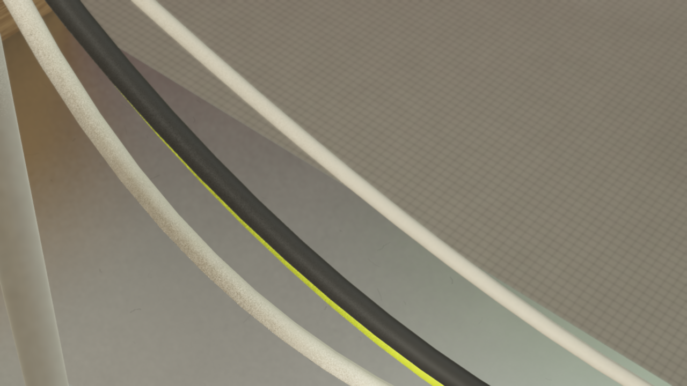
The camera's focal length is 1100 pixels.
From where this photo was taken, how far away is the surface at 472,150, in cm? about 189.4 cm
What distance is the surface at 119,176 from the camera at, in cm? about 35.6 cm
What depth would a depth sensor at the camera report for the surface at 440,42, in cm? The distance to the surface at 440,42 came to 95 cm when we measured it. 95 cm
